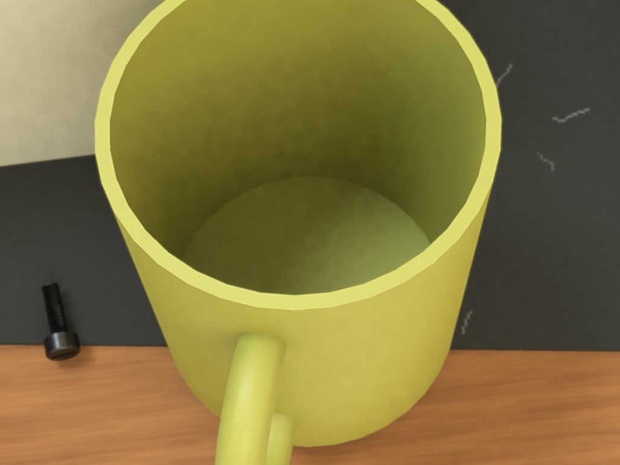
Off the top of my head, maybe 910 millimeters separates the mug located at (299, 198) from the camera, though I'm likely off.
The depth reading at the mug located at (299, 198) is 337 millimeters.
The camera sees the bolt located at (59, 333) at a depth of 316 millimeters.
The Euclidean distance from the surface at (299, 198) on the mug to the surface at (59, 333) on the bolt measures 78 millimeters.
